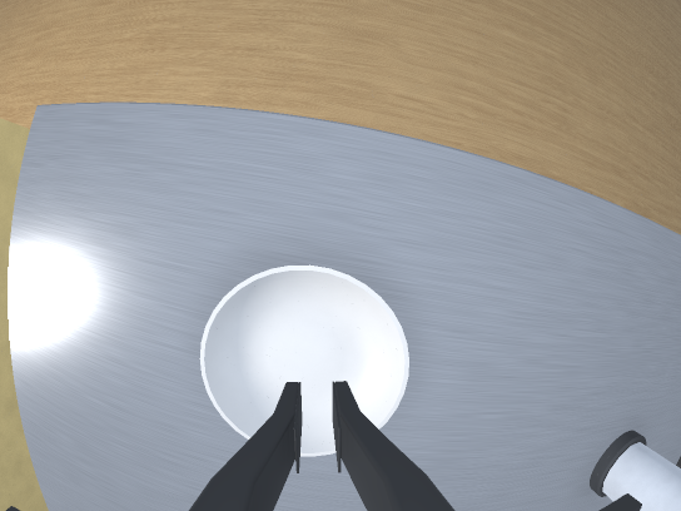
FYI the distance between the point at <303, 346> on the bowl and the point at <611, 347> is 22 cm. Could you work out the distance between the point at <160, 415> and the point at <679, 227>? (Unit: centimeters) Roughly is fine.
135
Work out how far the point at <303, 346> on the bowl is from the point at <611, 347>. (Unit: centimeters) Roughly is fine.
22
